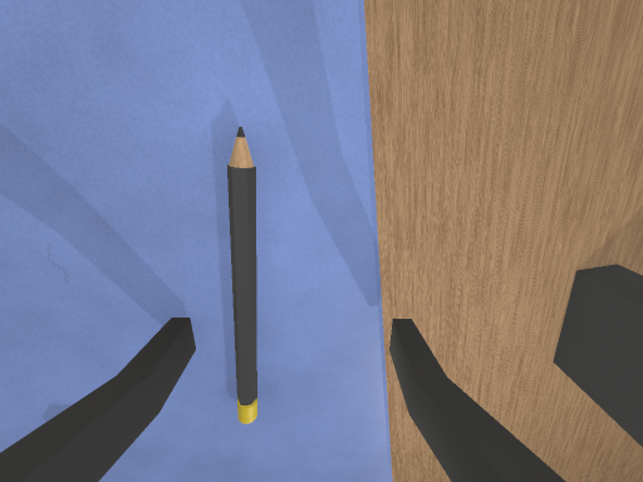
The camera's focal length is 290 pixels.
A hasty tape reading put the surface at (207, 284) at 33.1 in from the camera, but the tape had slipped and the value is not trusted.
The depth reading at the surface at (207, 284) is 3.8 in.
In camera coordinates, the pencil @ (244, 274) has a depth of 3.4 in.
